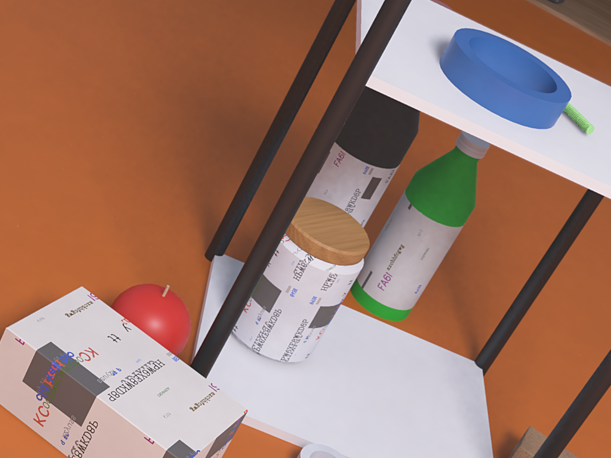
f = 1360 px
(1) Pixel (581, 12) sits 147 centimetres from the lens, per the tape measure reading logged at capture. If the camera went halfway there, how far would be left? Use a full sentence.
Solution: That would be 73.5 centimetres.
